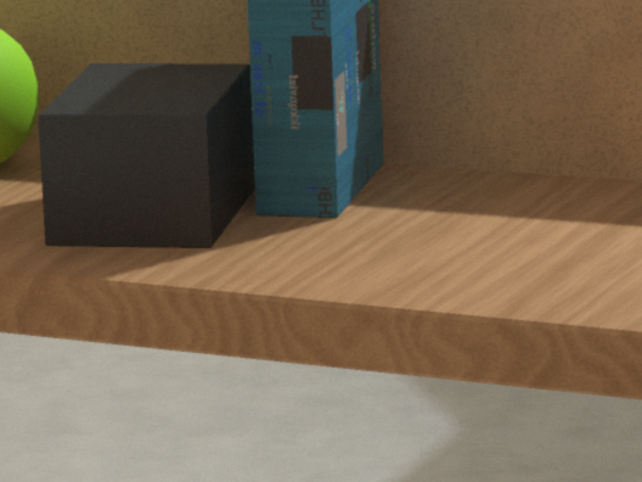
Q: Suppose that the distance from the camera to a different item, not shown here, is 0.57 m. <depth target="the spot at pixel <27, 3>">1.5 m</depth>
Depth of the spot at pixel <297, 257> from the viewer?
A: The spot at pixel <297, 257> has a depth from the camera of 1.34 m.
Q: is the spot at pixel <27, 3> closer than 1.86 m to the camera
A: yep
